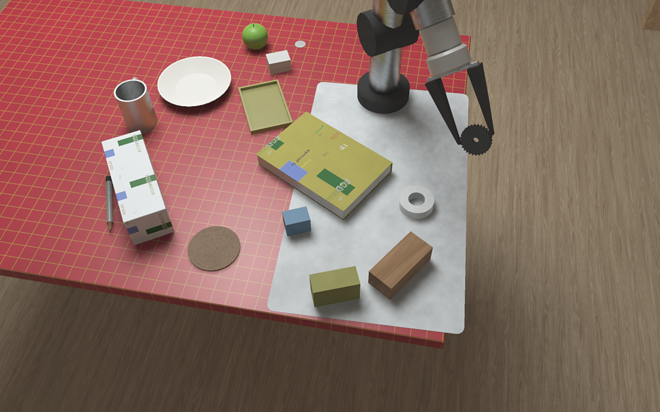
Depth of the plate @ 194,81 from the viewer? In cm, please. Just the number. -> 140.5
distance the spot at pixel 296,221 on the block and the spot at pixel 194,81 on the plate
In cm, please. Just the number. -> 48.3
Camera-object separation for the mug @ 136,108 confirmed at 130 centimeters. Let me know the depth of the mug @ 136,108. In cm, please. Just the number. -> 130
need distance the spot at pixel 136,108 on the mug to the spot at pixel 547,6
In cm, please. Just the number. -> 221.2
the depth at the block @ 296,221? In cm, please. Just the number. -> 116.3
